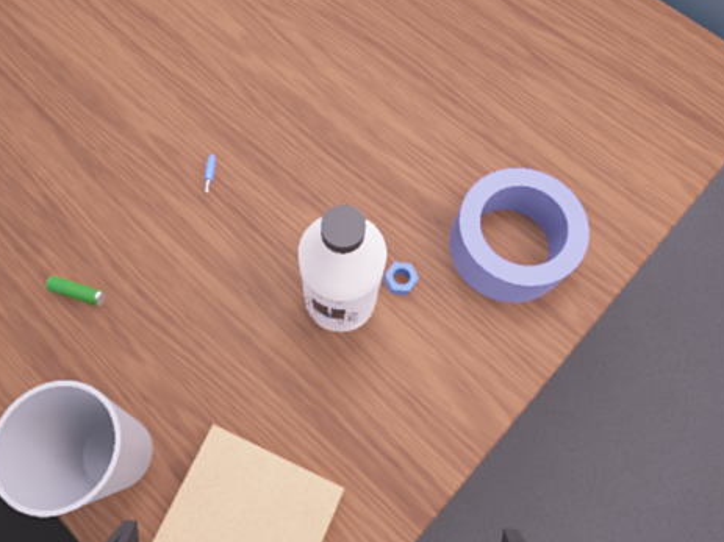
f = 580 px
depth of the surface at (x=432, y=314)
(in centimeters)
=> 52.2
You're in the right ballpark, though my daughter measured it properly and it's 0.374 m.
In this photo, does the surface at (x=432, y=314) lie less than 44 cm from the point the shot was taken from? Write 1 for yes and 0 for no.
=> 1
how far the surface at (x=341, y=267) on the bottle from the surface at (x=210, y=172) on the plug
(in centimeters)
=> 16.2
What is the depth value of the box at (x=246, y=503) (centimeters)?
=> 31.6
